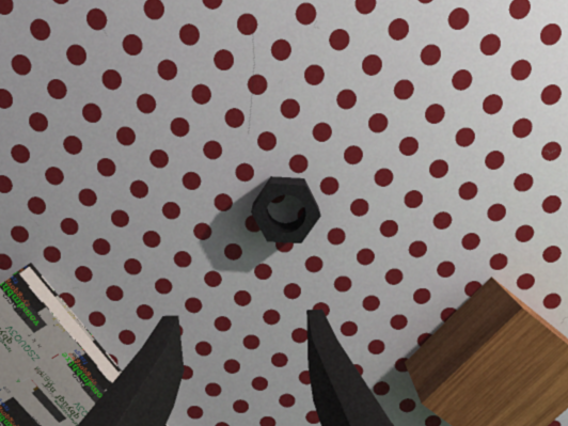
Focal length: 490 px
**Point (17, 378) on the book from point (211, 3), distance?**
24 cm.

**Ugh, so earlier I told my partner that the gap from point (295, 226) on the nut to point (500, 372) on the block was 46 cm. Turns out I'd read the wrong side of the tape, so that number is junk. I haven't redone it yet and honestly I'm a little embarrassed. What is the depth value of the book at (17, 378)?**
29 cm.

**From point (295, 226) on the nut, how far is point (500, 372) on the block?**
13 cm.

